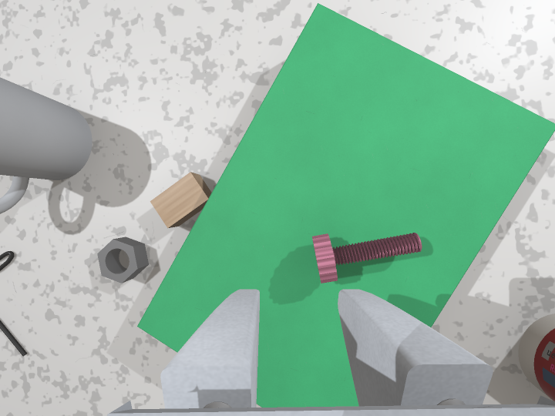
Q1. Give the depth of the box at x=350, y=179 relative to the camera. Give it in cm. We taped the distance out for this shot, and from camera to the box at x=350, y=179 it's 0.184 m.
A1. 18.4

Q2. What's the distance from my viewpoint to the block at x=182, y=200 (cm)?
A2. 22.1

